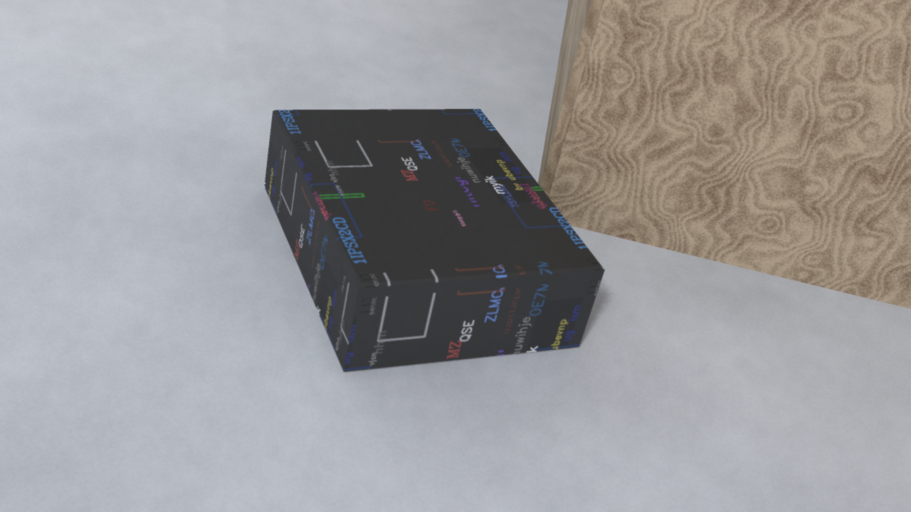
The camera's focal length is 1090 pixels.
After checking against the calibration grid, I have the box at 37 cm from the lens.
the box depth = 37 cm.
